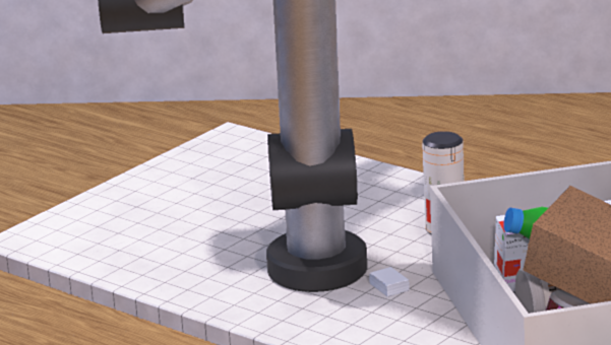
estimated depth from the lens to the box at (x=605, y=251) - 2.42 m.
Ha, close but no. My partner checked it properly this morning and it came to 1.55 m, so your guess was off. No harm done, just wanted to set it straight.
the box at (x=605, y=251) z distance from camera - 1.55 m.
